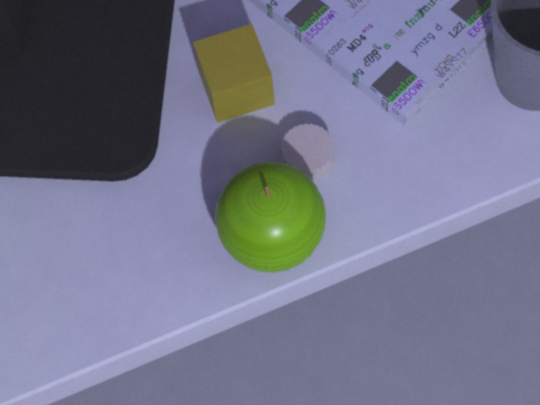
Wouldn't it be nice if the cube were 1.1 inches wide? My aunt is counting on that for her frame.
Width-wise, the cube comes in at 1.6 inches.
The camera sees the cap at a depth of 34.9 inches.
